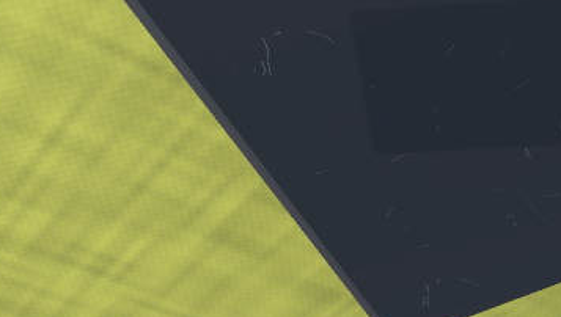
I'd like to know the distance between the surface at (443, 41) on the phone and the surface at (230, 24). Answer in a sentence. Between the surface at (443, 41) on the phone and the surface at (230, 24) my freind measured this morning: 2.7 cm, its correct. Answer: I get 2.7 cm.
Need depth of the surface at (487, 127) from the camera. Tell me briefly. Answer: 13.8 cm from the camera.
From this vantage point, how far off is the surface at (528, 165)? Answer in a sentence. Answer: The depth is 14.5 cm.
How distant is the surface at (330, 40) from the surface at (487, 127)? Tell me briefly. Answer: Straight line: 2.9 cm.
